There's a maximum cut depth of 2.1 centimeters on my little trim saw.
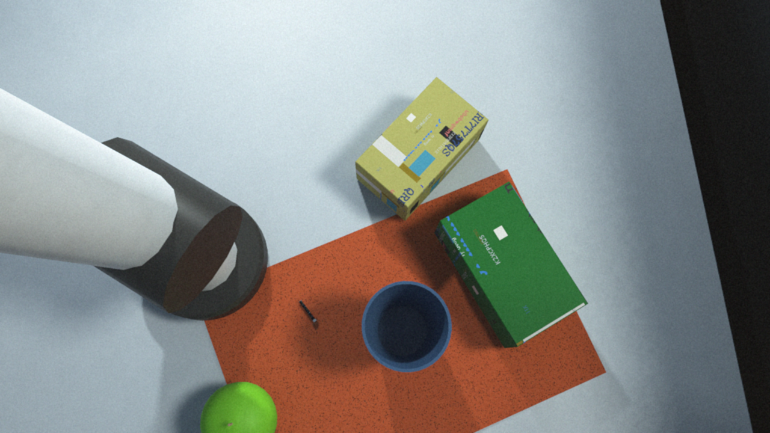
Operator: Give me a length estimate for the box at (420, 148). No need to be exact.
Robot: 15 centimeters
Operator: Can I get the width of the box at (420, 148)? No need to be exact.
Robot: 8 centimeters
